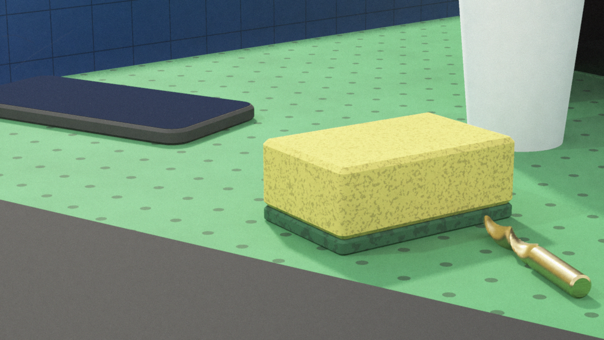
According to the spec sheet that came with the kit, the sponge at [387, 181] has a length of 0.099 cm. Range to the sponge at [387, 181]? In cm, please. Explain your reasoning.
0.099 cm can't be right, so I'll go by the picture.
Actual size ≈ 9.9 cm
Endpoints: (266, 203), (513, 163)
Size in pixels = sqrt((513 - 266)^2 + (203 - 163)^2) = 250 px
Focal length ≈ 1300 px
Depth = focal length * actual size / size in pixels = 1300 * 9.9 / 250 = 51.5 cm
